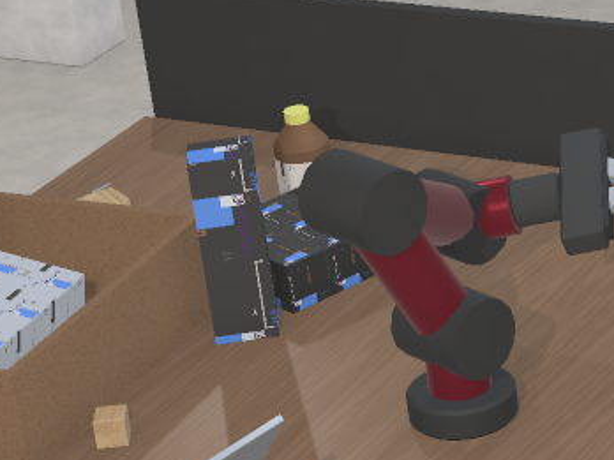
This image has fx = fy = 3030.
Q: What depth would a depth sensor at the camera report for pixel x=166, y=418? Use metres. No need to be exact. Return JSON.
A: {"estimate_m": 3.2}
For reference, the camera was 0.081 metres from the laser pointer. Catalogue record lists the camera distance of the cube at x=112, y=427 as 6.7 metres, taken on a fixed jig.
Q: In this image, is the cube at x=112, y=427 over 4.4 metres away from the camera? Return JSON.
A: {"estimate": true}
